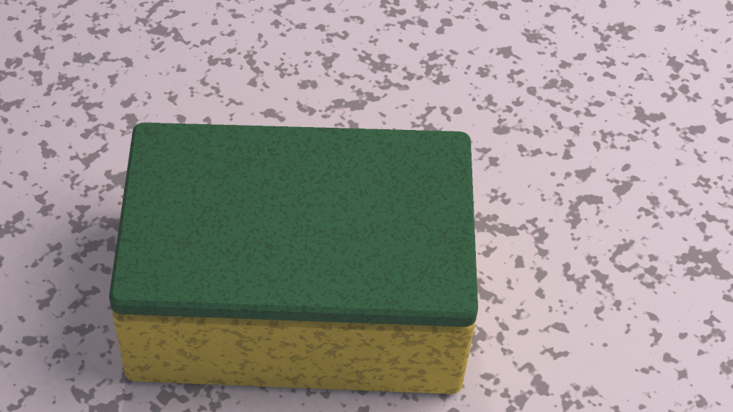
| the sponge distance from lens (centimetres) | 32.9 |
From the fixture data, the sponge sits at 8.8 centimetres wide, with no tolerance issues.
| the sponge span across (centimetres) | 8.8 |
